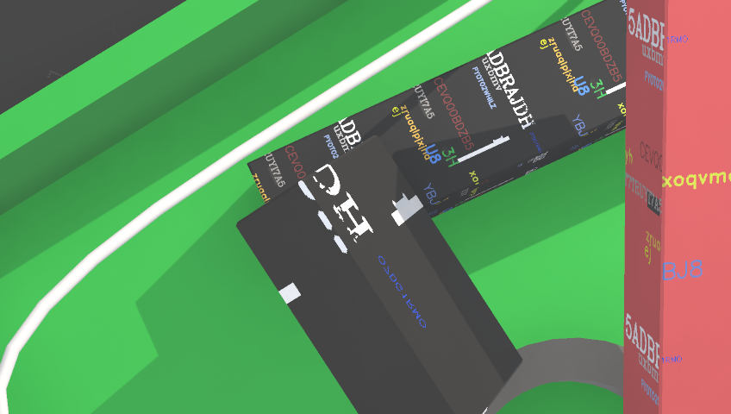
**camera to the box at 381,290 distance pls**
Close to 51.2 centimetres.

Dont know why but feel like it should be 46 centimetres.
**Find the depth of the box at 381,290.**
51.2 centimetres or so.

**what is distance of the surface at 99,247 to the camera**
Maybe 47.7 centimetres.

